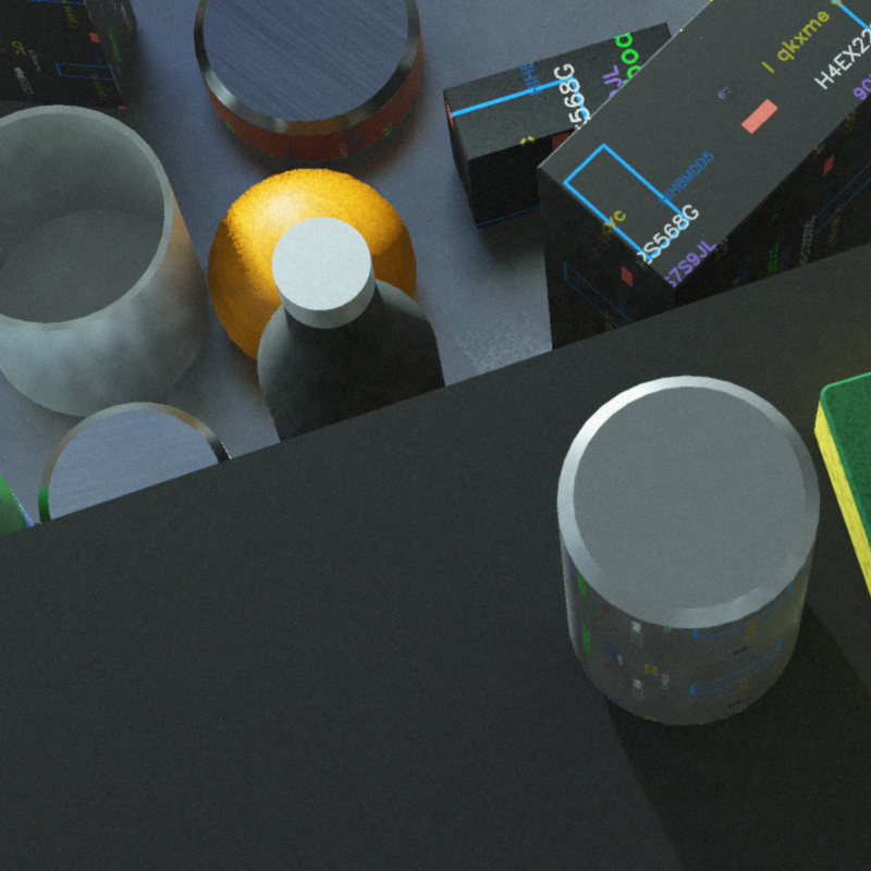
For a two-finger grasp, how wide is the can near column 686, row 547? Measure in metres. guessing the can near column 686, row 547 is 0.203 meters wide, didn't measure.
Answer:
0.063 meters
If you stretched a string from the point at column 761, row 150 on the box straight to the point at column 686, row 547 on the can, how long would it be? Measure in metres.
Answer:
0.243 meters
